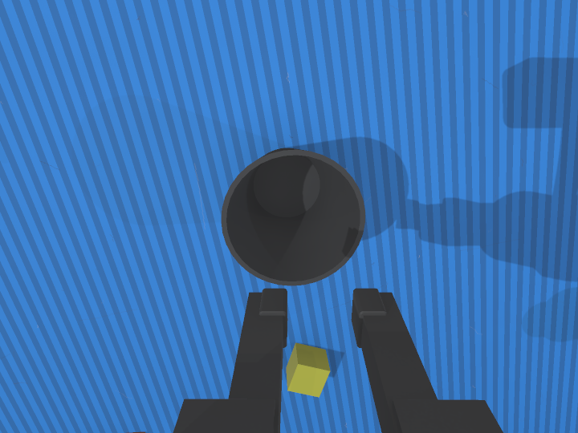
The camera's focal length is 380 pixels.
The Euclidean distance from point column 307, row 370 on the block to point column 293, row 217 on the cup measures 132 millimetres.
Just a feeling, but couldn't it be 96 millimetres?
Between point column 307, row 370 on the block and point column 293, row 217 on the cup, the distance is 132 millimetres.
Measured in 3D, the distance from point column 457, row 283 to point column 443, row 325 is 45 millimetres.
